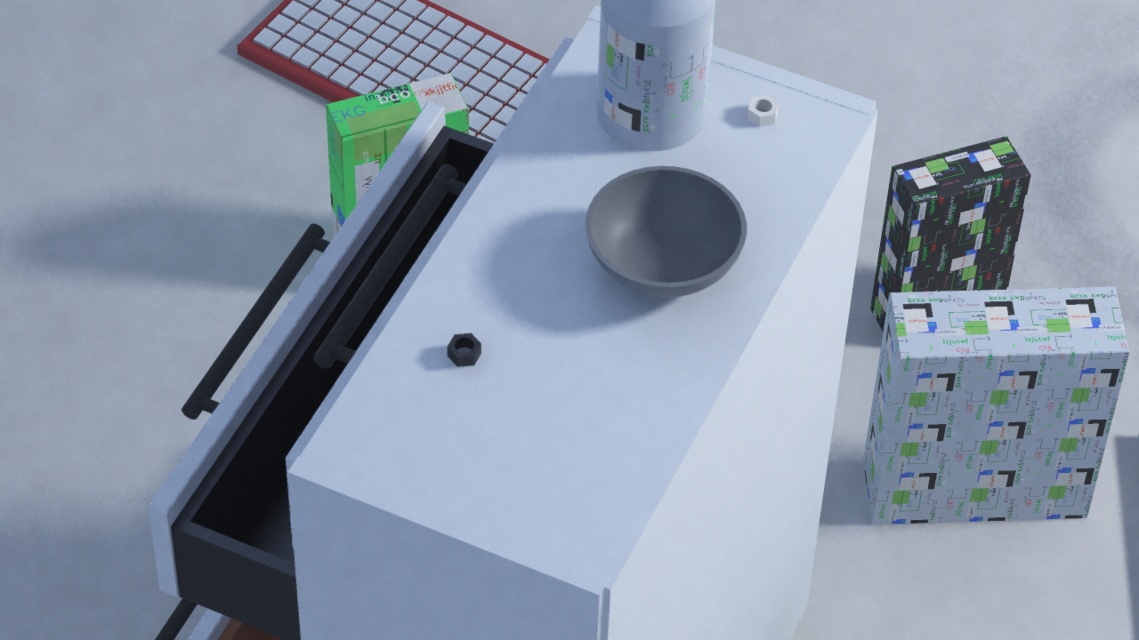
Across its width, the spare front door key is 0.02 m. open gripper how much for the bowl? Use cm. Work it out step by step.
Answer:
Depth ≈ 169.6 cm
Endpoints: (586, 232), (746, 232)
Apparent size = 746 - 586 = 160 px
Focal length ≈ 3100 px
True size = depth · apparent size / focal length = 169.6 · 160 / 3100 = 8.8 cm
